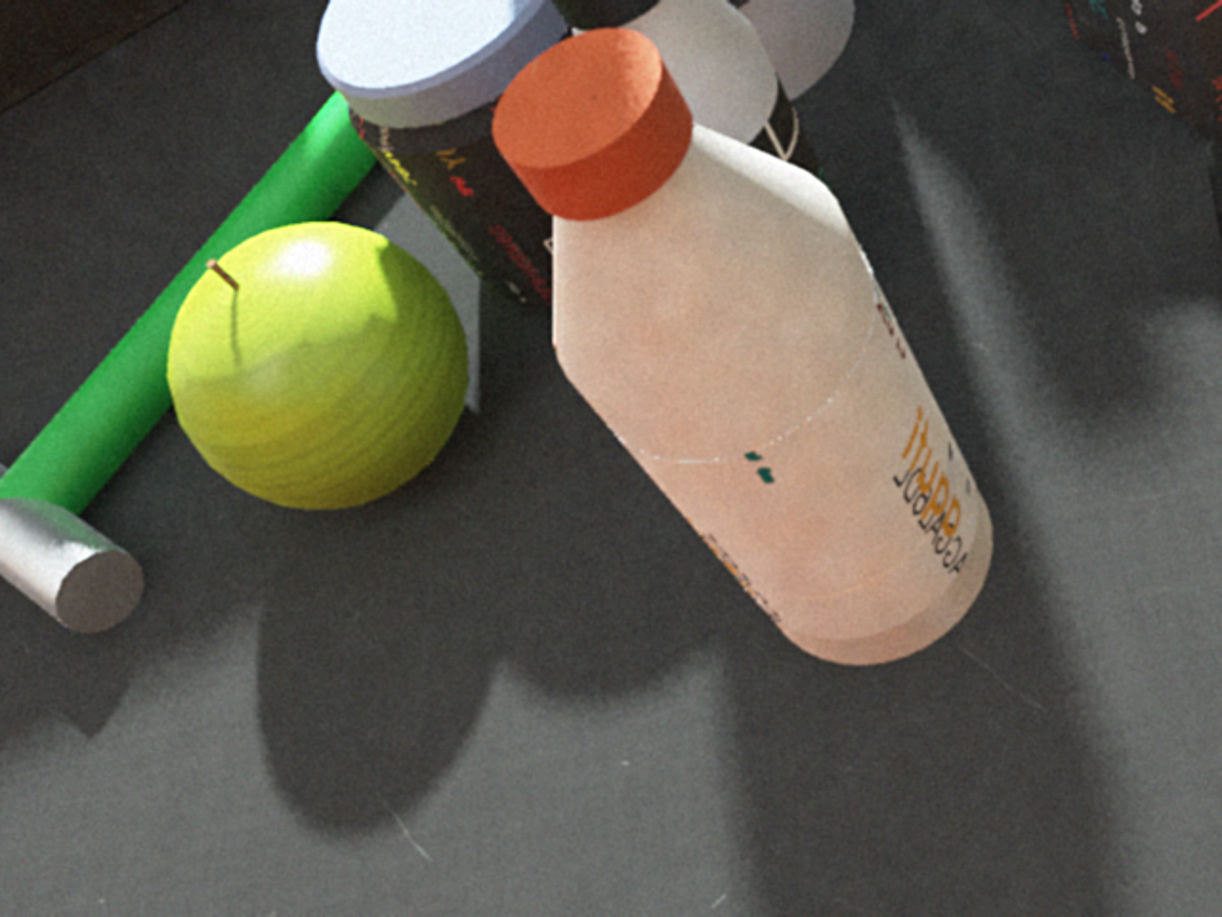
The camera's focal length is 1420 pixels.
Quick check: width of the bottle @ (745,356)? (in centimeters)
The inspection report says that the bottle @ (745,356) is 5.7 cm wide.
5.7 cm

